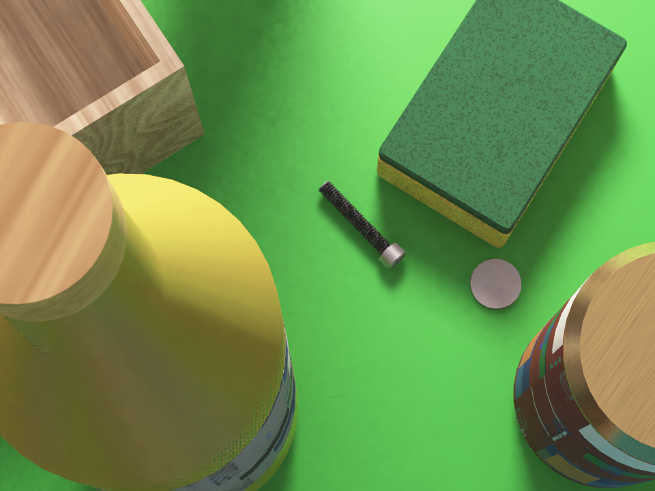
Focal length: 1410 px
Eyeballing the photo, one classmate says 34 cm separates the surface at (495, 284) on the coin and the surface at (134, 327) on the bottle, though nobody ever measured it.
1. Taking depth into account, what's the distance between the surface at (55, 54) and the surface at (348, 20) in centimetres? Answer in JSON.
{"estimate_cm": 11.4}
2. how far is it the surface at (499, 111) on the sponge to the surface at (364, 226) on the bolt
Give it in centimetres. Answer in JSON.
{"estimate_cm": 6.6}
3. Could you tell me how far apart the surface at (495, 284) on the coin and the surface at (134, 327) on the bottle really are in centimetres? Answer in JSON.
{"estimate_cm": 27.1}
